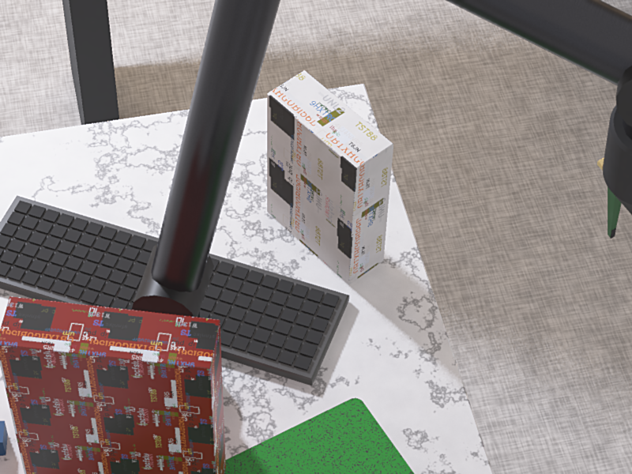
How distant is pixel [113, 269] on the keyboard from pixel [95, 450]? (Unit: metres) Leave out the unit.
0.32
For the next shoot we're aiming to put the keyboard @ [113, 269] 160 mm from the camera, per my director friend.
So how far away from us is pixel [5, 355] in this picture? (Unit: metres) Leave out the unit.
1.59
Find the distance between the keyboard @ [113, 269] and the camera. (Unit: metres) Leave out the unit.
1.97
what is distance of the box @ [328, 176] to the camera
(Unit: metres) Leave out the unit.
1.87
